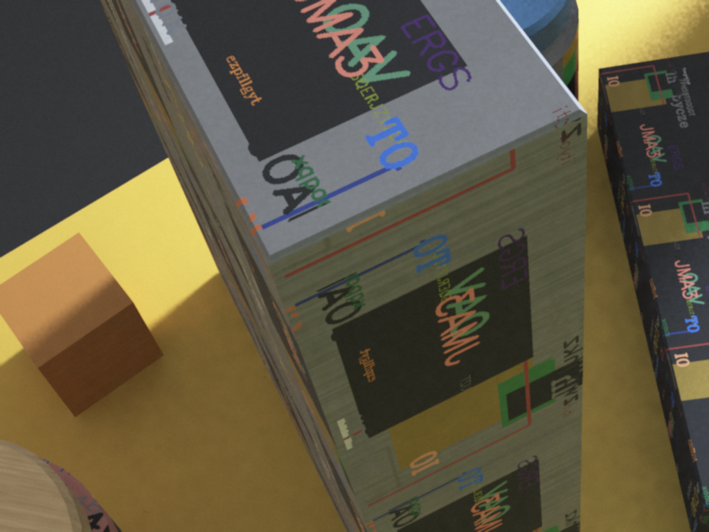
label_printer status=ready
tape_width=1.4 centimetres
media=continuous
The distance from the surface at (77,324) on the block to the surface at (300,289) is 29.7 centimetres.
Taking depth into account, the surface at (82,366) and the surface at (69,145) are 138.9 centimetres apart.
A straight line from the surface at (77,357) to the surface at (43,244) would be 8.8 centimetres long.
